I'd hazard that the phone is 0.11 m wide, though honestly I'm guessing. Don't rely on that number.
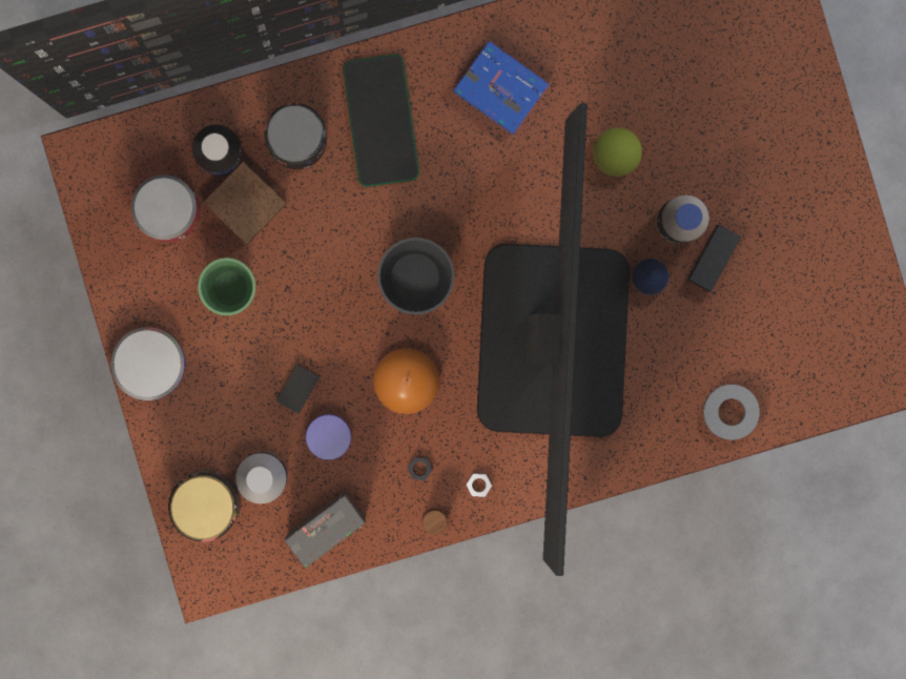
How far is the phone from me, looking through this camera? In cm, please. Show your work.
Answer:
Physical size ≈ 7.2 cm
Opposite edges: (350, 124), (411, 116)
Apparent size = √((411 - 350)² + (124 - 116)²) = 62 px
Focal length ≈ 3830 px
Distance = focal length · physical size / apparent size = 3830 · 7.2 / 62 = 444.8 cm
